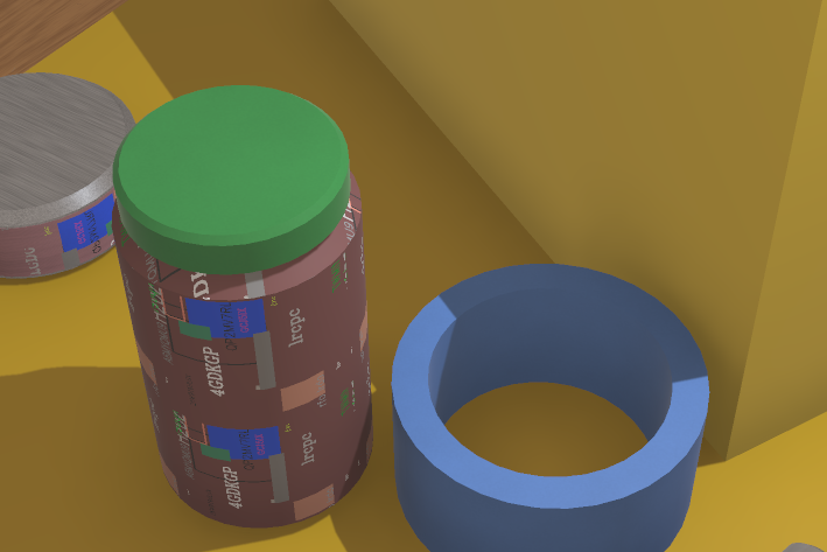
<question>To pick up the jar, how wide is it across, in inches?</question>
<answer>2.7 inches</answer>
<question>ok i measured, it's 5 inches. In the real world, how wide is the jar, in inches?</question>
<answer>5 inches</answer>
